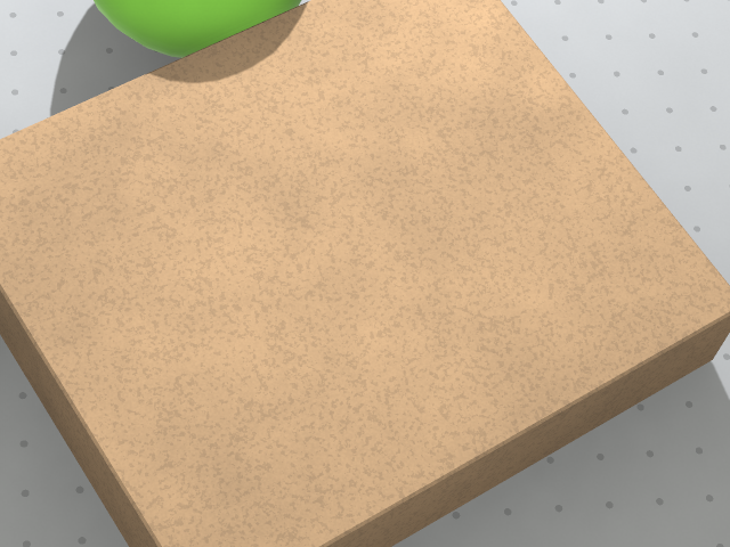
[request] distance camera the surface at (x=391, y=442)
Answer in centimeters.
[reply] 49cm from the camera.
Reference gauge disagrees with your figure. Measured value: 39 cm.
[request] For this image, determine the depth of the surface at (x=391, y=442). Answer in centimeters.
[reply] 39cm.
